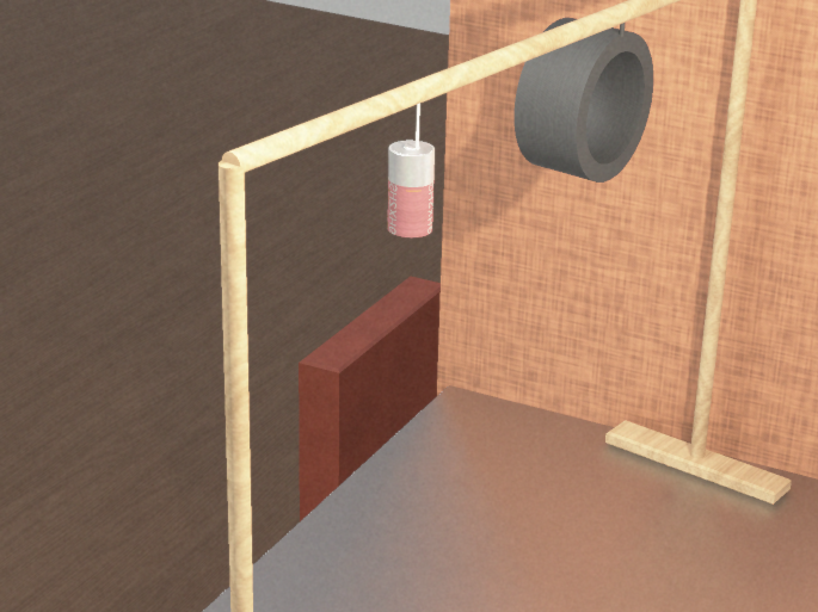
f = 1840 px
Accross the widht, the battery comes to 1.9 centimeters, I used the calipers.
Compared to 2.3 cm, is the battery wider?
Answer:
no
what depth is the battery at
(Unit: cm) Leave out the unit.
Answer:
79.2
